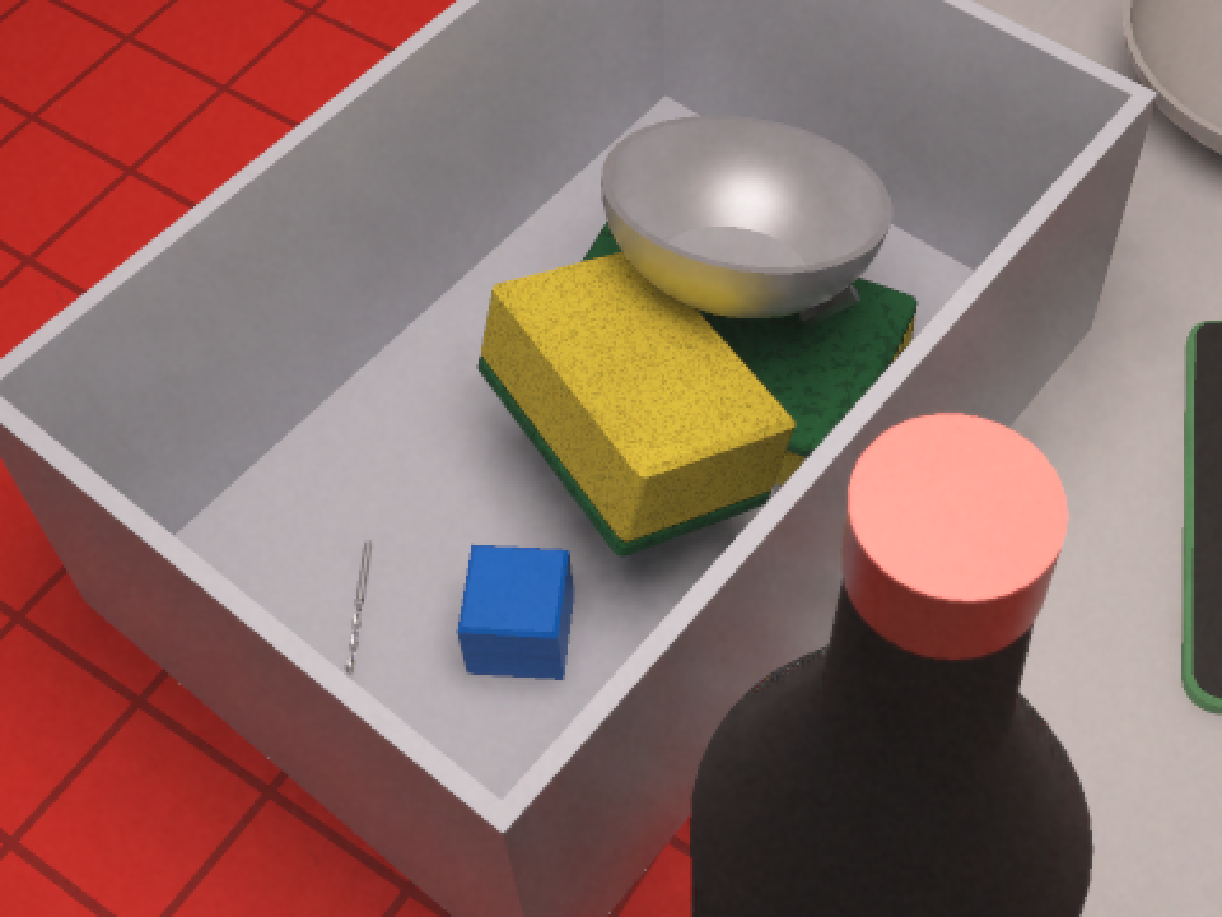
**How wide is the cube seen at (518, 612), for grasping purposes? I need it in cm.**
Around 3.3 centimeters

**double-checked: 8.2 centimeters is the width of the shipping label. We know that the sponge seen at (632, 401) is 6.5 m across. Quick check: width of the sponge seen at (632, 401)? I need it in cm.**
I think there's been a mix-up: it looks like 6.5 centimeters, not 6.5 m.

